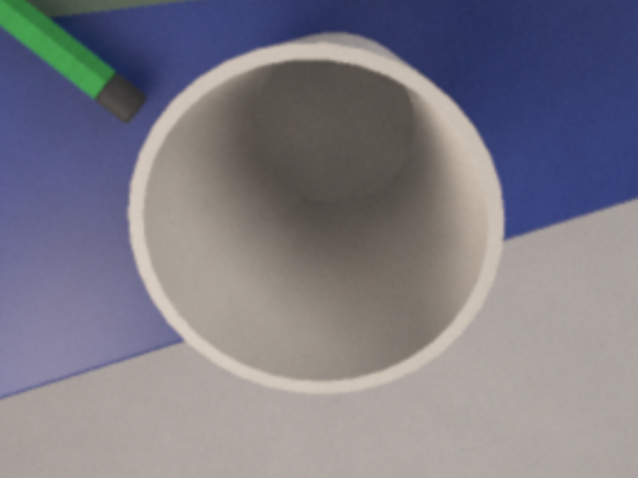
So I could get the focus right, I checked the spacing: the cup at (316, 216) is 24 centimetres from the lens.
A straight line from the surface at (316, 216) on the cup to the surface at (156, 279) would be 8 centimetres long.
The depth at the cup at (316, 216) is 24 centimetres.
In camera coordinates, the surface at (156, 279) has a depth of 17 centimetres.
